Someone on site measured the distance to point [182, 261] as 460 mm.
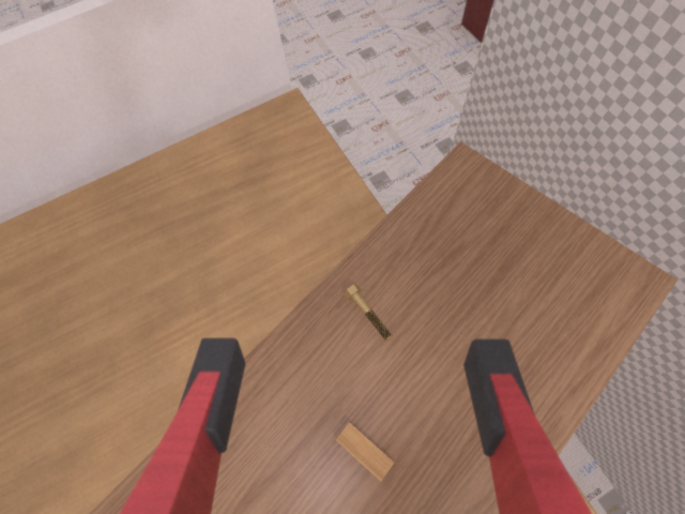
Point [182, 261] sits 460 mm from the camera.
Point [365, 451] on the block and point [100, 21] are 518 mm apart.
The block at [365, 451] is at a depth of 361 mm.
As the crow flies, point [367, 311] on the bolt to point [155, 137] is 414 mm.
